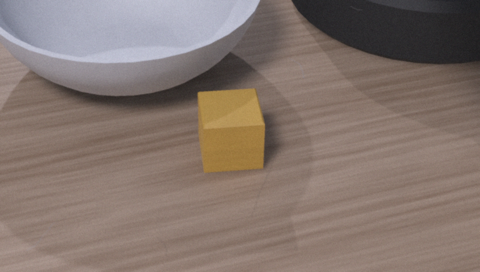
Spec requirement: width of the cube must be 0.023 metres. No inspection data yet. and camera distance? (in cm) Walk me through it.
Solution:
True span ≈ 2.7 cm
Endpoints: (199, 132), (264, 128)
Apparent span = √((264 - 199)² + (132 - 128)²) = 65 px
Focal length ≈ 850 px
Distance from the camera = focal length × true span / apparent span = 850 × 2.7 / 65 = 35.3 cm
